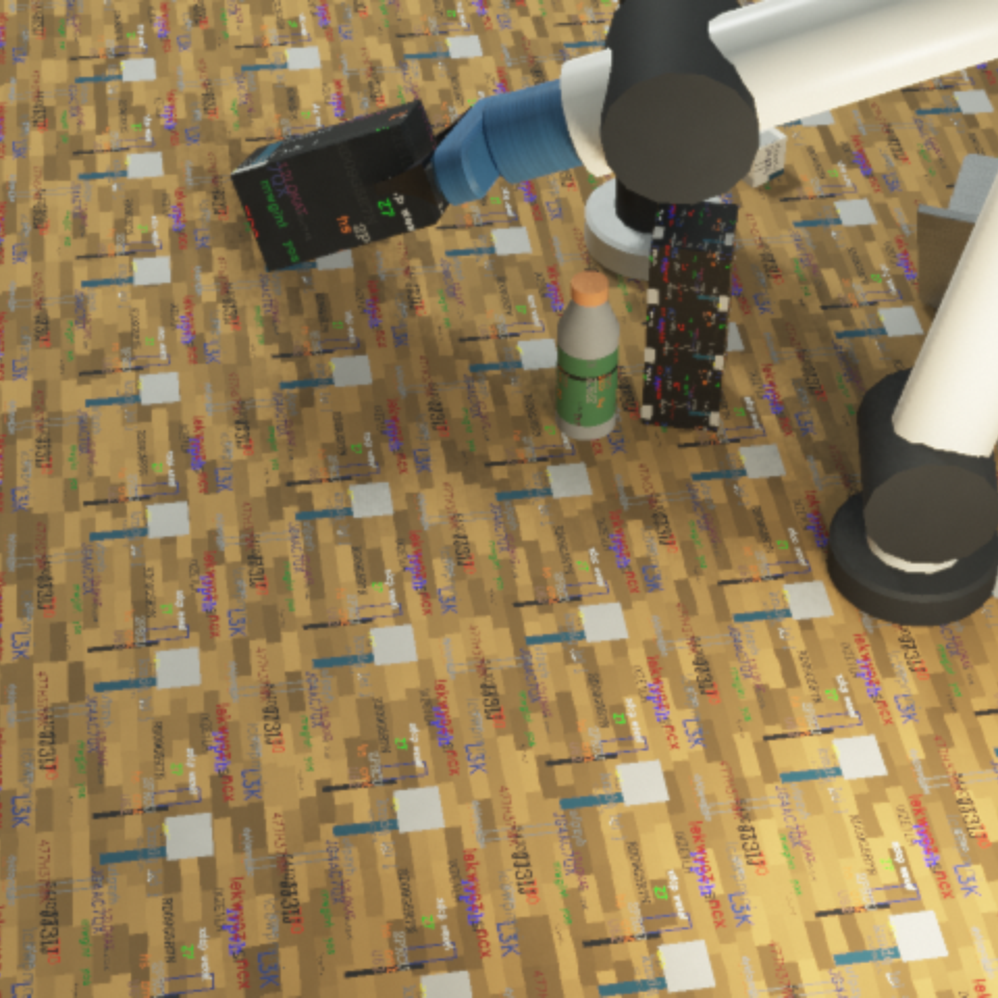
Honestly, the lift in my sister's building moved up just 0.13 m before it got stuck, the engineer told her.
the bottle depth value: 2 m
